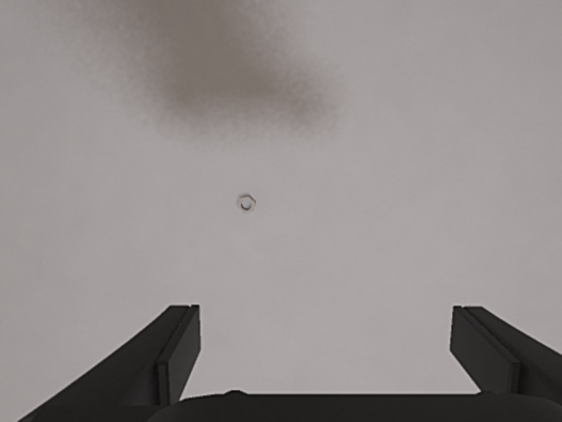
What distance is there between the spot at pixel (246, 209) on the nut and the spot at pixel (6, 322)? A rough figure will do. 24 cm
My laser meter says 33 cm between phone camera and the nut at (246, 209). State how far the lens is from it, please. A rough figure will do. 33 cm
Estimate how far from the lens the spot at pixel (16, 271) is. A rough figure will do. 36 cm
